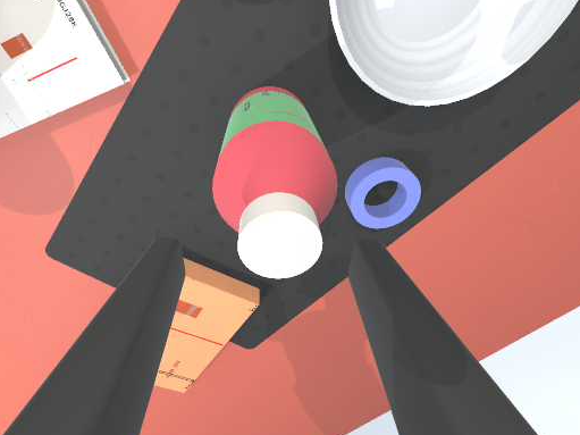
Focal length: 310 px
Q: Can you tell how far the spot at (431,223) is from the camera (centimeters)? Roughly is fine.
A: 28
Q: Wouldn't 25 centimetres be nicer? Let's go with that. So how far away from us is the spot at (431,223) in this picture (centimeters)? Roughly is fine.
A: 28
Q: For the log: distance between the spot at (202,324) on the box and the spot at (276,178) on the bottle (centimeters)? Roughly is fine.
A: 23
